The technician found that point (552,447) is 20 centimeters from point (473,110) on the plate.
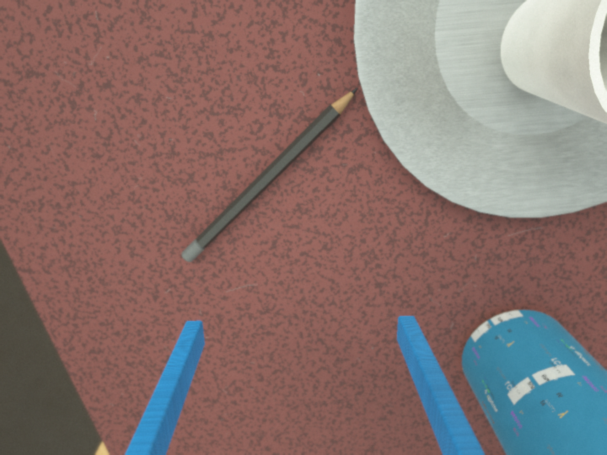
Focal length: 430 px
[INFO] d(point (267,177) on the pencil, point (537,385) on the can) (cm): 21
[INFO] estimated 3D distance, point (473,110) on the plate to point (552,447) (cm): 20
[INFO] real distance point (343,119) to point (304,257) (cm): 10
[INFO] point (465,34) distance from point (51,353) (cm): 105
